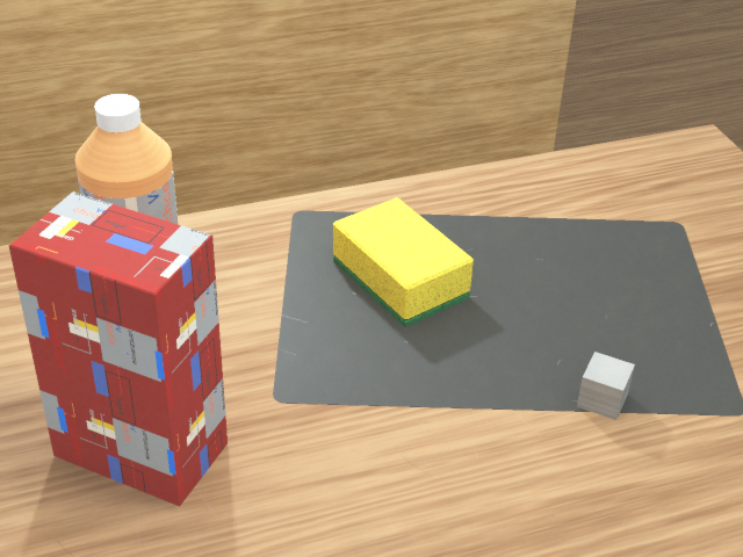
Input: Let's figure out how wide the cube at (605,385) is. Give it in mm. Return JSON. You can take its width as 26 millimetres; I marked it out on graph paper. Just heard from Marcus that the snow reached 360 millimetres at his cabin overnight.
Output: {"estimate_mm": 26}
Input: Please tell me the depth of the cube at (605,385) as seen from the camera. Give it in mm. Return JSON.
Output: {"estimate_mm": 655}
